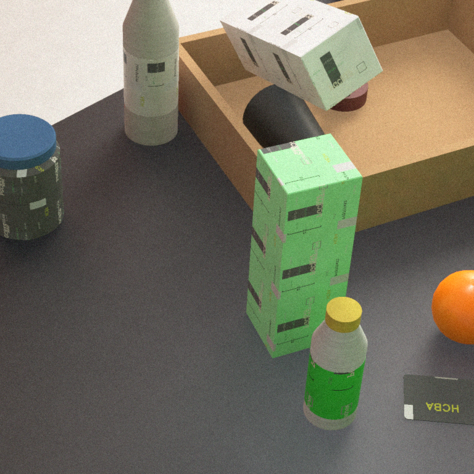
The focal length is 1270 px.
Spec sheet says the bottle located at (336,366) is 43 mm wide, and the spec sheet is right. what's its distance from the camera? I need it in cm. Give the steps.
Physical size = 4.3 cm (your figure)
Endpoints: (308, 359), (363, 367)
Size in pixels = √((363 − 308)² + (367 − 359)²) = 56 px
Depth = focal length × physical size / size in pixels = 1270 × 4.3 / 56 = 97.5 cm
